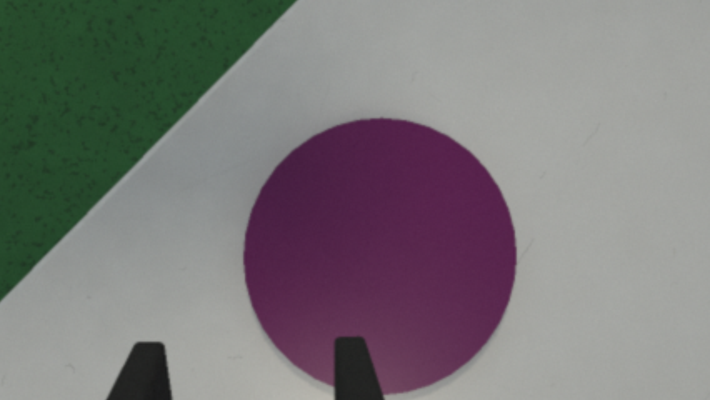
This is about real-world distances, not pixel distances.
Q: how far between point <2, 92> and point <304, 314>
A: 90 cm
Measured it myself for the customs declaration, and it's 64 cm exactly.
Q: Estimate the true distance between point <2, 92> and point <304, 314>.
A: 64 cm
